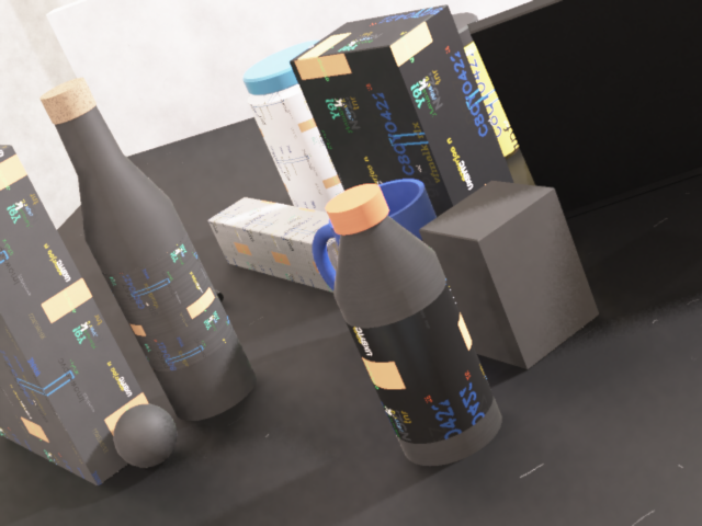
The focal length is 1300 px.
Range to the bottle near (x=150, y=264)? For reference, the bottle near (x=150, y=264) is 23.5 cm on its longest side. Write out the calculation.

Real size = 23.5 cm, as given
Edges: (60, 84), (223, 411)
Size in the image = √((223 − 60)² + (411 − 84)²) = 365 px
Distance from the camera = focal length × real size / size in the image = 1300 × 23.5 / 365 = 83.7 cm
